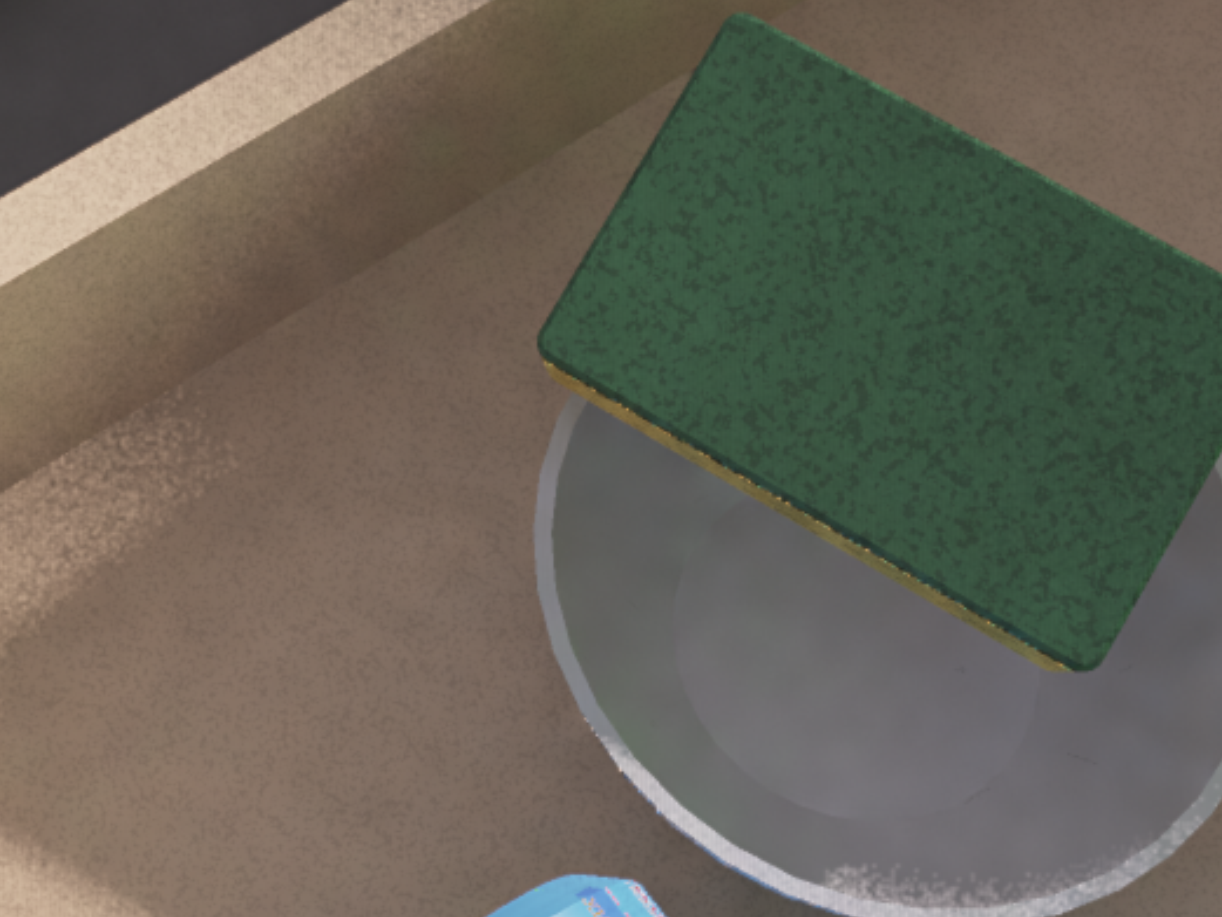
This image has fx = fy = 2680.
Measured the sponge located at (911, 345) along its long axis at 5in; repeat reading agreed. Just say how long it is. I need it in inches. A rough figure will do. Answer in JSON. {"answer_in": 5}
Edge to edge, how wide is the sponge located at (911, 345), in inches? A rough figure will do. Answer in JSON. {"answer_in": 3}
